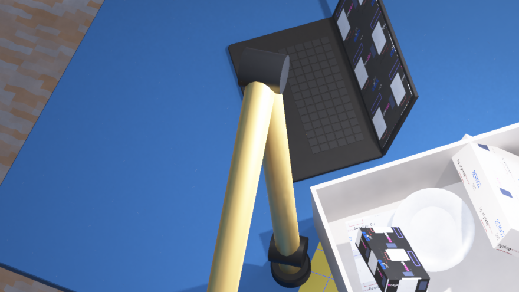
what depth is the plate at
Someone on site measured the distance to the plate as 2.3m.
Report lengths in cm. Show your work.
Distance ~ 230.0 cm, as given
There's nothing to calculate: the depth is 230.0 cm.
